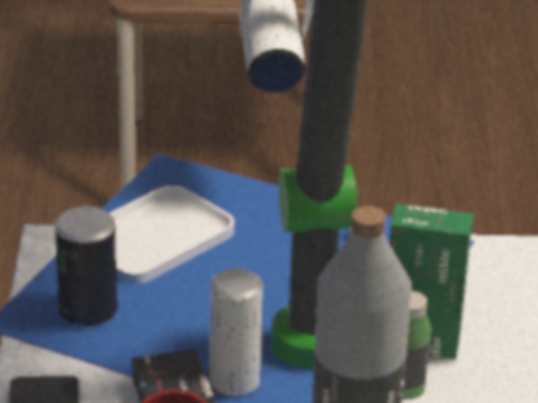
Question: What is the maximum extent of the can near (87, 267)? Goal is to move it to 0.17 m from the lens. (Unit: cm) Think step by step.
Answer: Distance ≈ 209.0 cm
Edges: (84, 207), (89, 326)
Apparent size = √((89 - 84)² + (326 - 207)²) = 119 px
Focal length ≈ 1920 px
Actual size = distance × apparent size / focal length = 209.0 × 119 / 1920 = 13.0 cm
